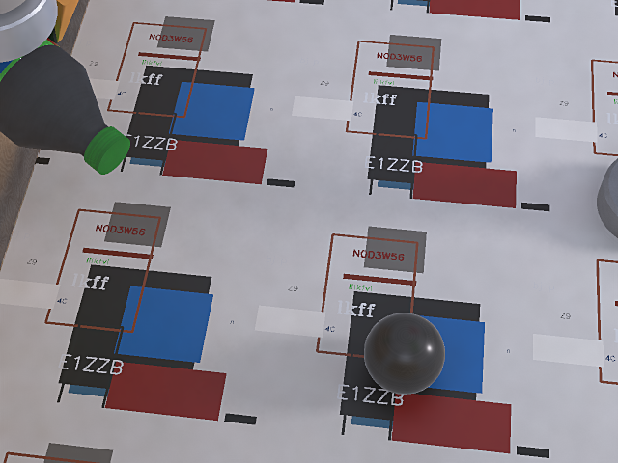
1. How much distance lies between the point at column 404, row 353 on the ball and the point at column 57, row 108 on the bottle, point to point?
around 33.1 centimeters
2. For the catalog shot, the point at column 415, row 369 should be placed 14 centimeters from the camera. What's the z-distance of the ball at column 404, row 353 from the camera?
around 81.4 centimeters
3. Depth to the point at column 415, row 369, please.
around 81.5 centimeters
